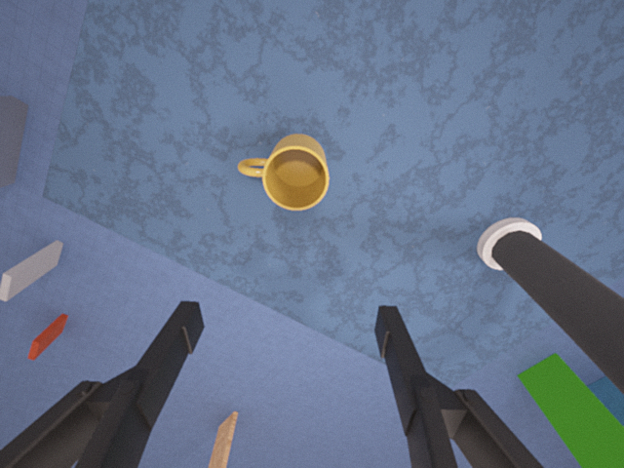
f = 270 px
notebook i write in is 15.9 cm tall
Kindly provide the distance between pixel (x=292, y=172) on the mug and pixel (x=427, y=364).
About 52.4 cm.
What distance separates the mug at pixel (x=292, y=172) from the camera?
About 39.6 cm.
